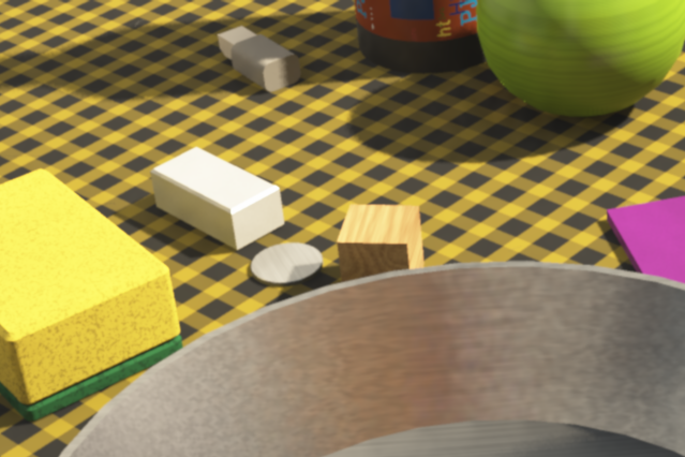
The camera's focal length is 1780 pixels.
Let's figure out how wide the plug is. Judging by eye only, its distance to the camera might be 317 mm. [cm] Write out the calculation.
Distance ≈ 75.7 cm
Edge pixels: (245, 76), (268, 40)
Apparent size = √((268 - 245)² + (76 - 40)²) = 43 px
Physical size = distance × apparent size / focal length = 75.7 × 43 / 1780 = 1.8 cm
